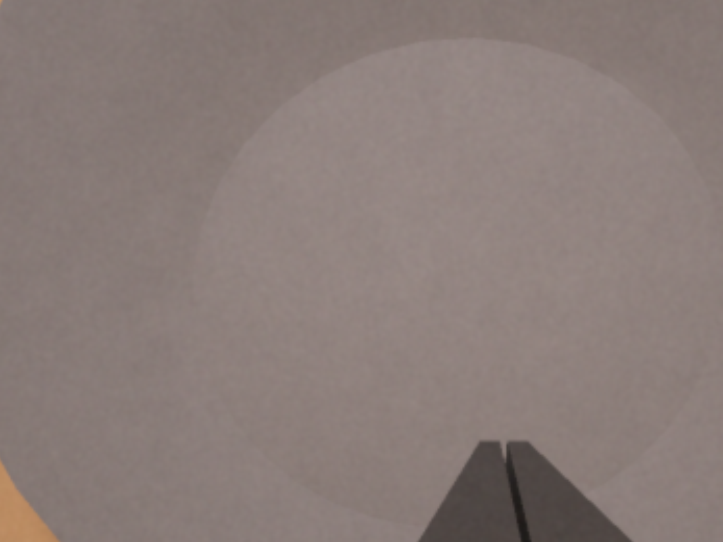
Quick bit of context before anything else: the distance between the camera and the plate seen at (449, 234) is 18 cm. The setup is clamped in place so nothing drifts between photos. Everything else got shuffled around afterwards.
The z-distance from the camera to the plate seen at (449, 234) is 18 cm.
